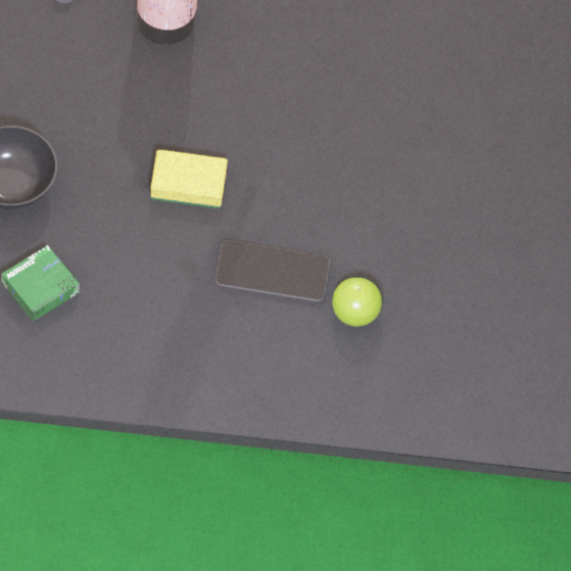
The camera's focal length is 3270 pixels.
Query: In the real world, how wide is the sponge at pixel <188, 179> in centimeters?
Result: 10 cm
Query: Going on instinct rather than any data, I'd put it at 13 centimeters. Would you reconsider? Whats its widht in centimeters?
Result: 10 cm wide.
